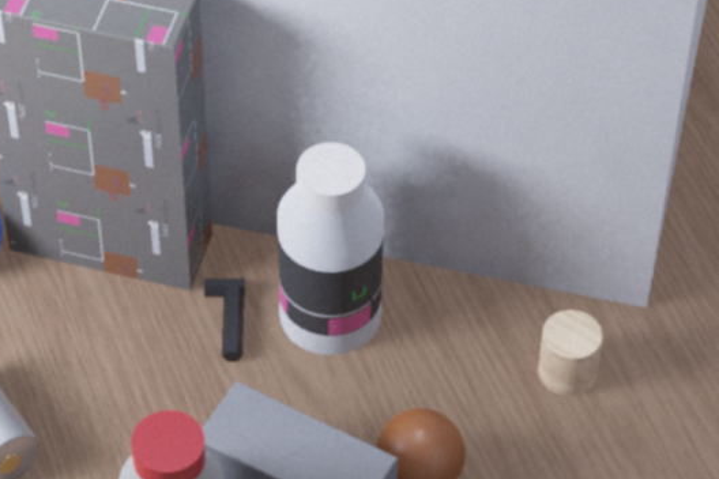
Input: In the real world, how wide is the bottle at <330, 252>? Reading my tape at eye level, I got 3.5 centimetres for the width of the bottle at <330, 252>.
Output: 3.5 centimetres
